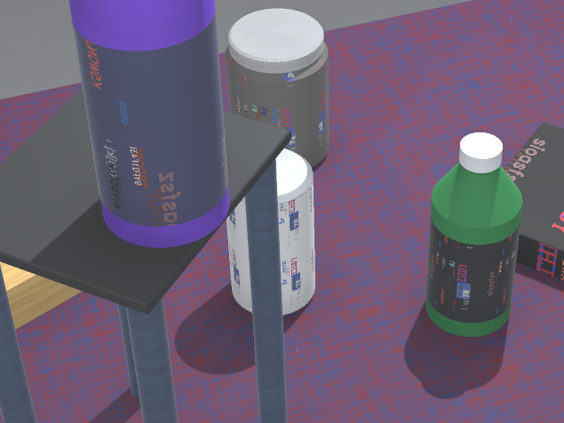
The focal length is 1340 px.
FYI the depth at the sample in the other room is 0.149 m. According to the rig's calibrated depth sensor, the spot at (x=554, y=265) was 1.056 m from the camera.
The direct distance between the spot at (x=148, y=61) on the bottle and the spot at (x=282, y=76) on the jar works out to 0.475 m.
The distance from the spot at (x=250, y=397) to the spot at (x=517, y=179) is 0.302 m.
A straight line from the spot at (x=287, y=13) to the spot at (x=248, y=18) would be 0.034 m long.
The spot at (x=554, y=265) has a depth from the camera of 1.056 m.
